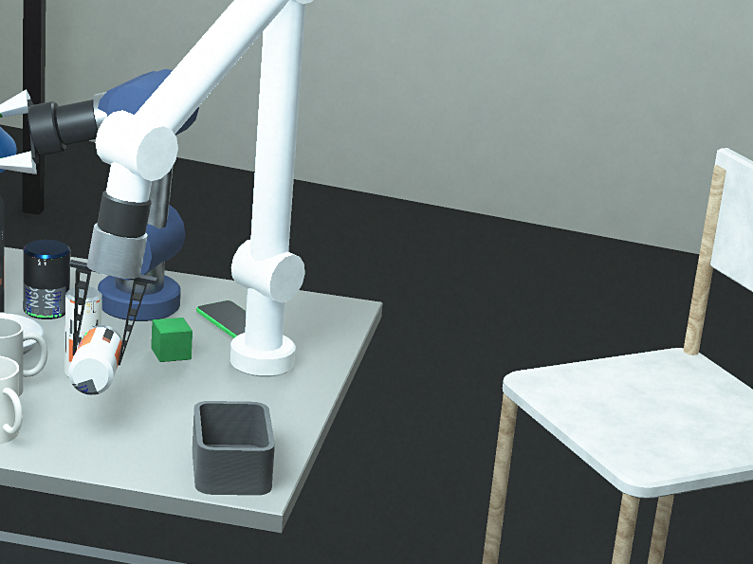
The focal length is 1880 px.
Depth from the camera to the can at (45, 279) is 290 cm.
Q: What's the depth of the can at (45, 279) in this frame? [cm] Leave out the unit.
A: 290
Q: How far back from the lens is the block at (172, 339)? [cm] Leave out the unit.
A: 281
